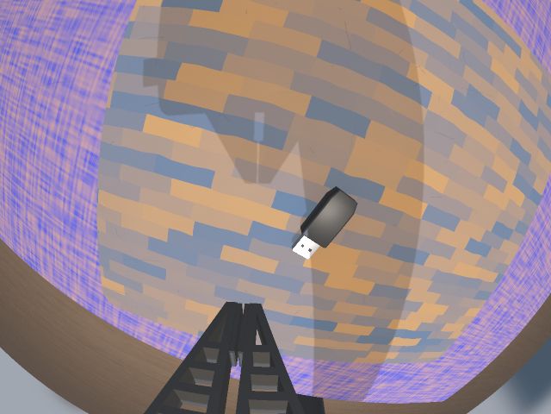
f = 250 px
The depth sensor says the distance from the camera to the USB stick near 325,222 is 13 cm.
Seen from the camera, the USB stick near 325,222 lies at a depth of 13 cm.
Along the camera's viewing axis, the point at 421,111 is 11.7 cm out.
